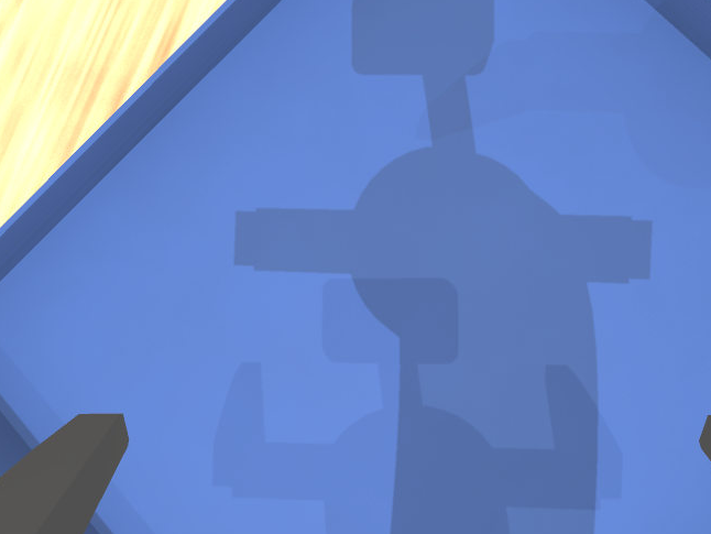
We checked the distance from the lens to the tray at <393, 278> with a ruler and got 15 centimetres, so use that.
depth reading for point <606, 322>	14 centimetres.
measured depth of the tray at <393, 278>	15 centimetres.
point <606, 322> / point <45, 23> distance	20 centimetres.
